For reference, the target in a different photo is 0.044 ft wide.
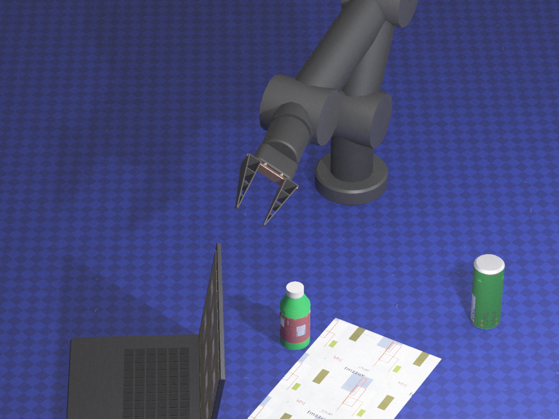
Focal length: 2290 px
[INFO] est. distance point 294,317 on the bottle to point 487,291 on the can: 1.1 ft
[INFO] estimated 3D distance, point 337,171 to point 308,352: 1.5 ft
